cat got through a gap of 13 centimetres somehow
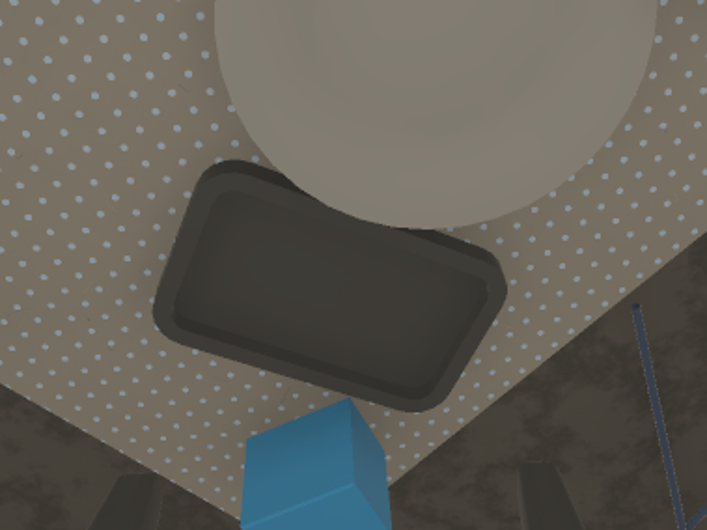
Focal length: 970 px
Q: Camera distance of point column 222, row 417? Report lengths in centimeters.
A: ~47.1 centimetres
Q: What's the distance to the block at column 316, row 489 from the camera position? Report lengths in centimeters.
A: ~42.4 centimetres
